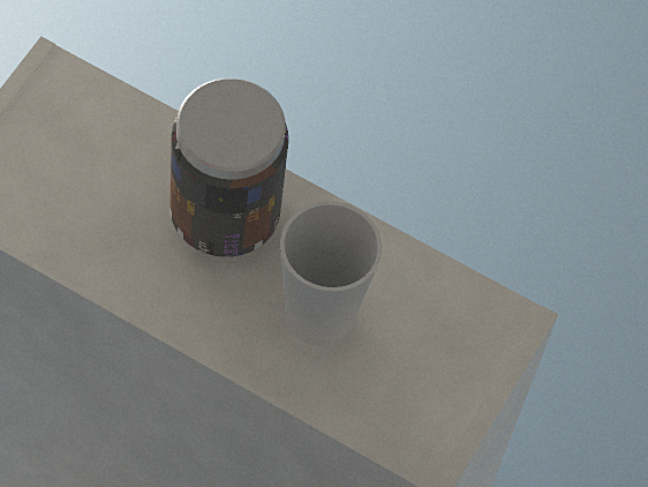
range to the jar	1.51 m
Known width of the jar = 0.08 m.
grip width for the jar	0.08 m
